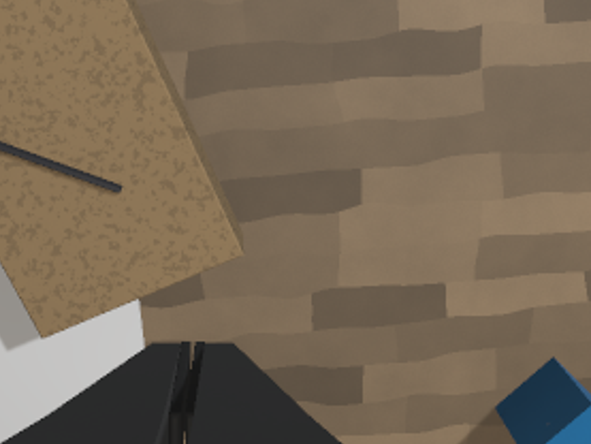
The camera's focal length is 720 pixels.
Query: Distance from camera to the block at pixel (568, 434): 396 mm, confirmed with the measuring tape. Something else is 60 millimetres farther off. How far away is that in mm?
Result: 456 millimetres
